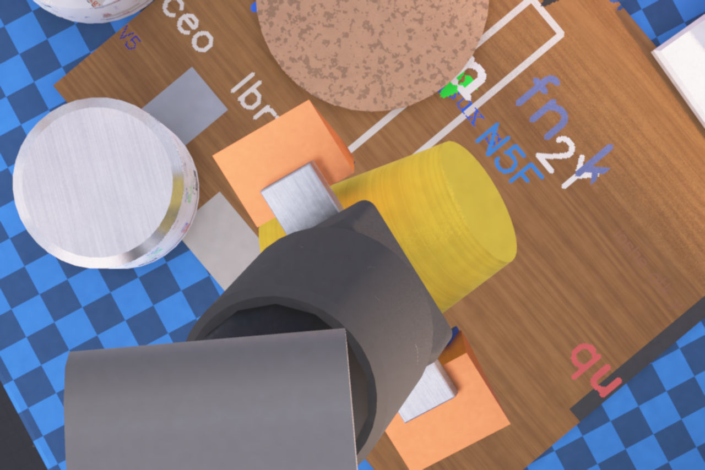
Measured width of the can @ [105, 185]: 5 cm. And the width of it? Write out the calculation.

True span = 5.0 cm (from the question)
There's nothing to calculate: the width is 5.0 cm.
